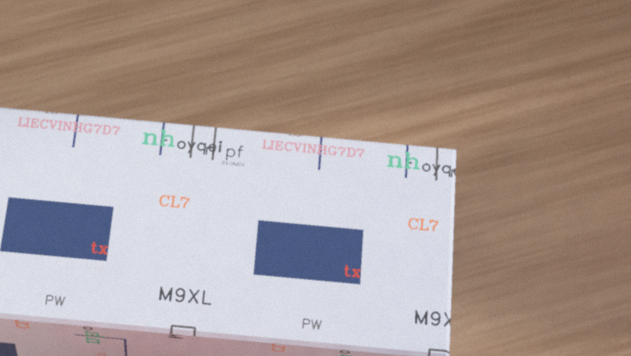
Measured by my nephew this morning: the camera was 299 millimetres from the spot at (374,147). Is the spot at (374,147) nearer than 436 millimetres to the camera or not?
yes
